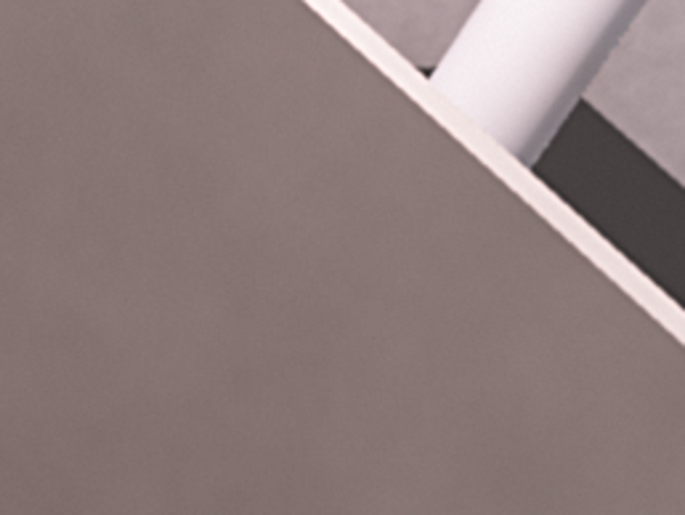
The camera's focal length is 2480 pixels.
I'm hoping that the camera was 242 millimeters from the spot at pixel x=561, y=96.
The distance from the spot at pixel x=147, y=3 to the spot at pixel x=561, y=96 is 811 millimeters.
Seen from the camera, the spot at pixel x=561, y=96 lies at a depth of 1507 millimeters.
